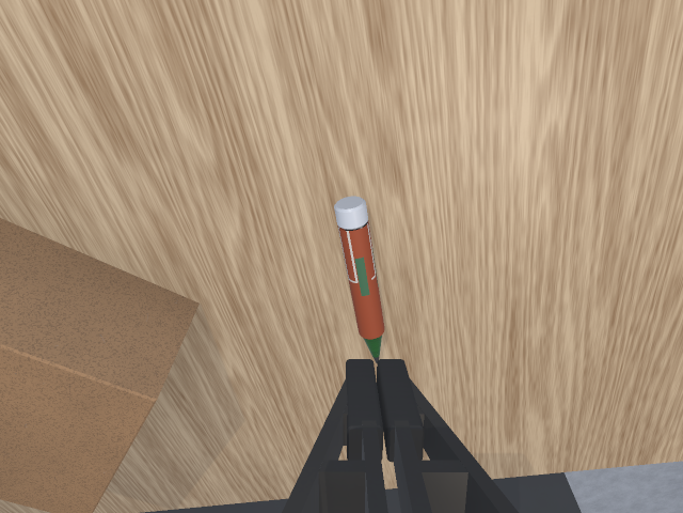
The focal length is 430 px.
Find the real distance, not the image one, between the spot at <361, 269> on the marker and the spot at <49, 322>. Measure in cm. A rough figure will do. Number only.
13

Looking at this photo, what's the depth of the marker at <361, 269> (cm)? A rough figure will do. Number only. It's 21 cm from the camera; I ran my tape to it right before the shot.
21

